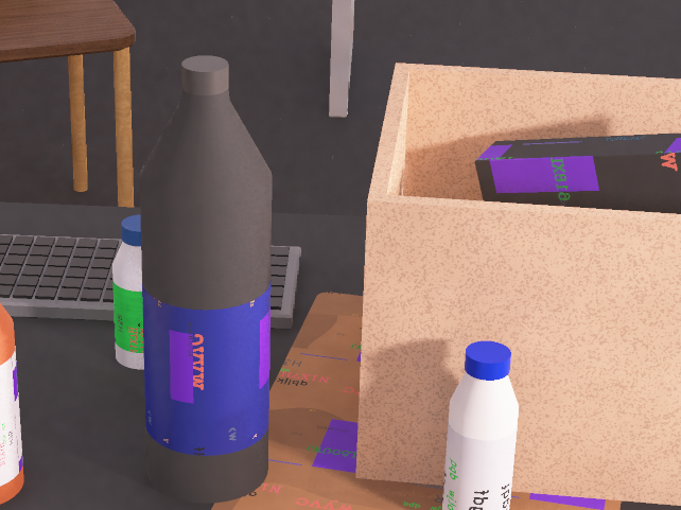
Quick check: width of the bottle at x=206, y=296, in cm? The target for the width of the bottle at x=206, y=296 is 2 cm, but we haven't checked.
Around 8.5 cm.

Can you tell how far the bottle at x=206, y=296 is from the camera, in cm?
Around 117.2 cm.

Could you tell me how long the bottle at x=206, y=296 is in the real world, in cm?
Around 31.7 cm.

